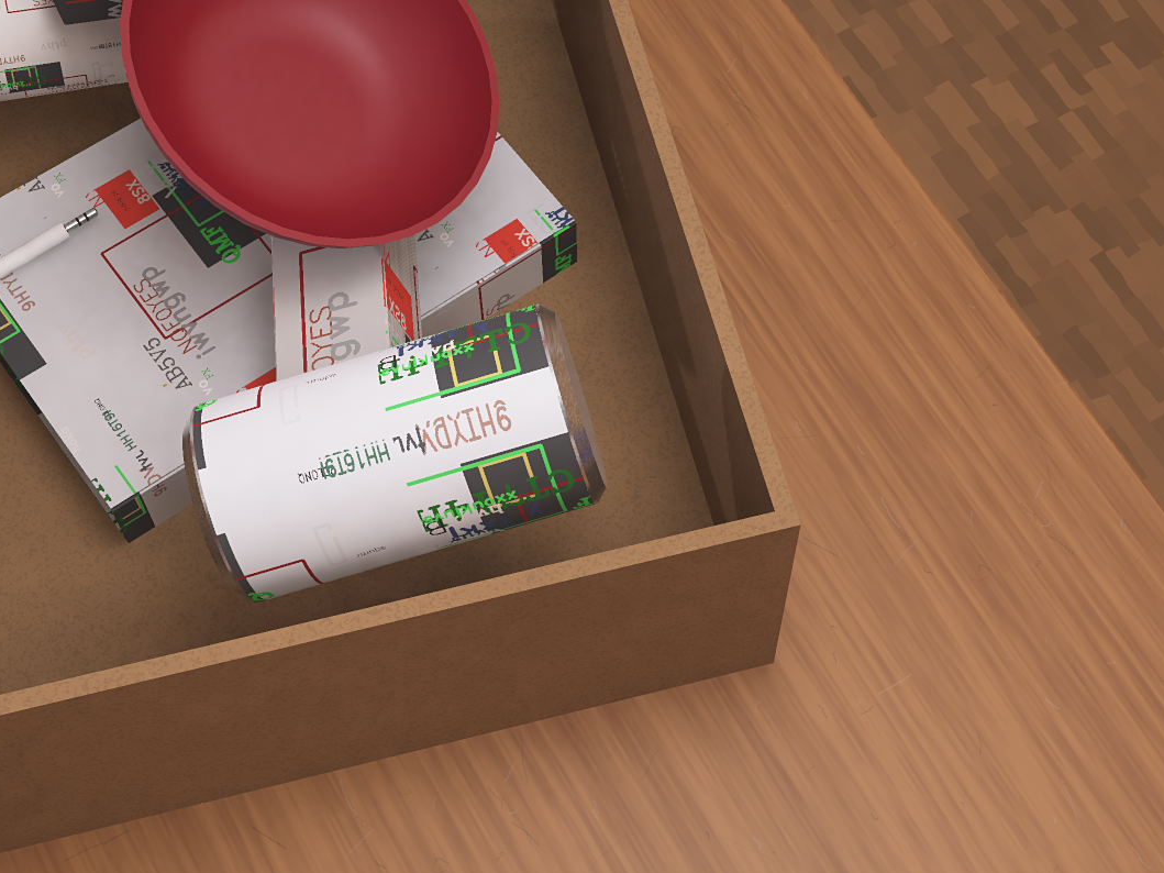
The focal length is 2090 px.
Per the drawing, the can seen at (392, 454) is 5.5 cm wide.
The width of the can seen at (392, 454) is 5.5 cm.
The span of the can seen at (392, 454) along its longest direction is 10.5 cm.
